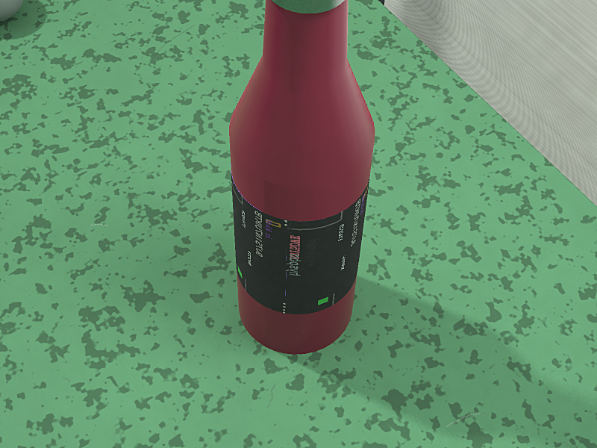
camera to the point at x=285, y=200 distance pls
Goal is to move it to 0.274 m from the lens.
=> 0.391 m
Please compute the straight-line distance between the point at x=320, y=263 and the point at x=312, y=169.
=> 0.064 m
